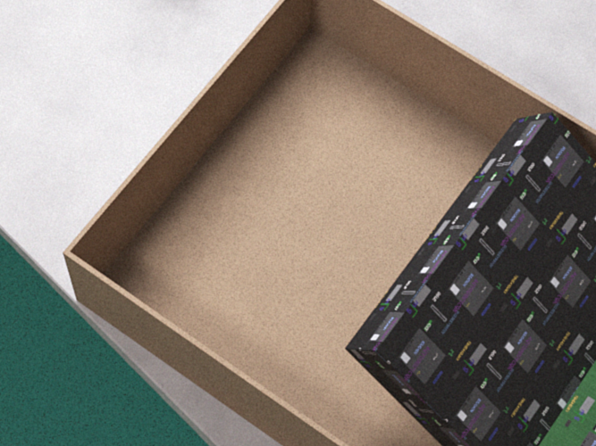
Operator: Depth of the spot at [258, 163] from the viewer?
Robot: 4.8 ft
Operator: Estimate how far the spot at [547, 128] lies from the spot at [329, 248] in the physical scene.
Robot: 0.8 ft
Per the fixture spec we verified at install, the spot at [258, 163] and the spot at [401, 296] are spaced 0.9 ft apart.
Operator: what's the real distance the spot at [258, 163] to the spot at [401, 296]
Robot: 0.9 ft
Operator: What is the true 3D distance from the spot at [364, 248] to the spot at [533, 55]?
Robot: 1 ft
